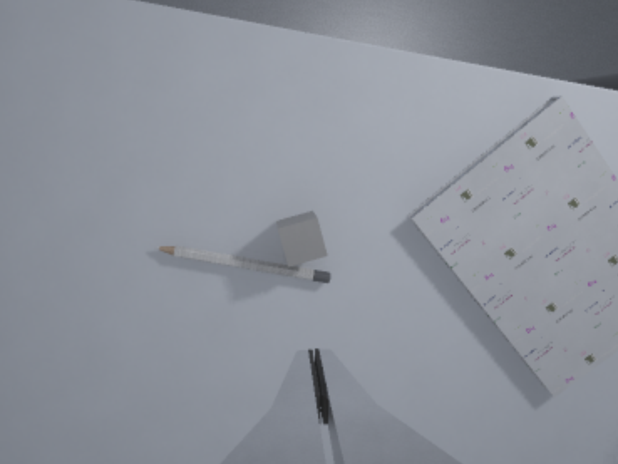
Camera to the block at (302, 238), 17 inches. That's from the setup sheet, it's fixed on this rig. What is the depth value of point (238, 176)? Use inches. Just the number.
18
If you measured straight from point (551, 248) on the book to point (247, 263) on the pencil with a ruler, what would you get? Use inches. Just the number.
12
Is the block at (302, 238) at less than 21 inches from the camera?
yes
